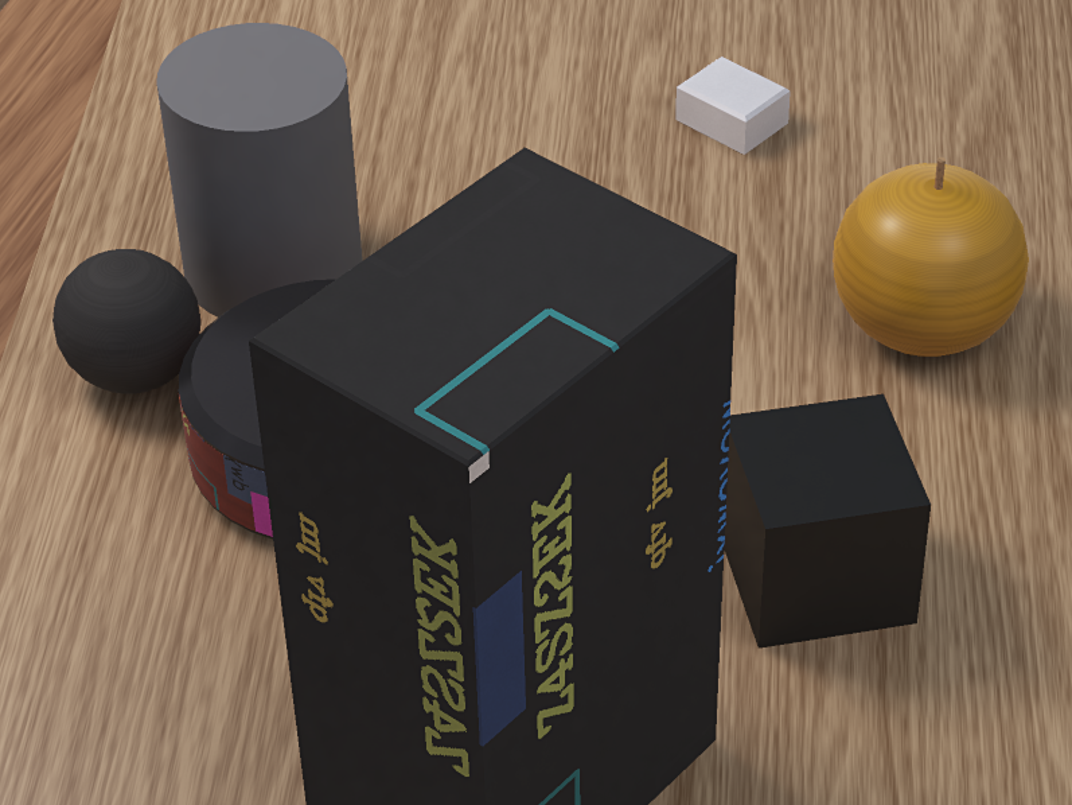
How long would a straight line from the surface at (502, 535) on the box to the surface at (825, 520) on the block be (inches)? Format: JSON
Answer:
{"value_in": 6.2}
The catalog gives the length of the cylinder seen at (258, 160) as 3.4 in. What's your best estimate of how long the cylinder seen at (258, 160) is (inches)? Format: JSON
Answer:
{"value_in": 3.4}
